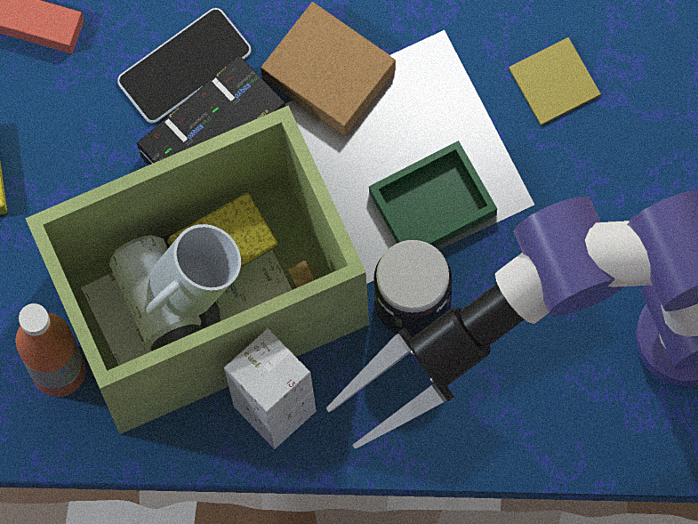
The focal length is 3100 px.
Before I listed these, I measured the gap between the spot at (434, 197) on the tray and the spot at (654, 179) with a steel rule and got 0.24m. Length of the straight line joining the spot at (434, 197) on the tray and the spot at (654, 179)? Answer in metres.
0.24
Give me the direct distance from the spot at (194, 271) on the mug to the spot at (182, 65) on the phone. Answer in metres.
0.28
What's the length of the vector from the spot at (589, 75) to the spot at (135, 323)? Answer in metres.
0.56
